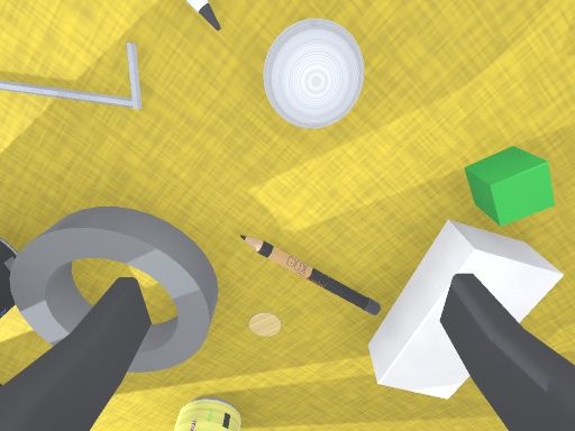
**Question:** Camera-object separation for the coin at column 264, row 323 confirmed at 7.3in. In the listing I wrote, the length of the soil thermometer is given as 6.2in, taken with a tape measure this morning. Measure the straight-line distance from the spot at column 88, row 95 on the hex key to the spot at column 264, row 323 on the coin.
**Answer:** approximately 5.7in

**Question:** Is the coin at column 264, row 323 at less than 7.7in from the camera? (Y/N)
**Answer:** Y

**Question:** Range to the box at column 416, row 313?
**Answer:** approximately 6.1in

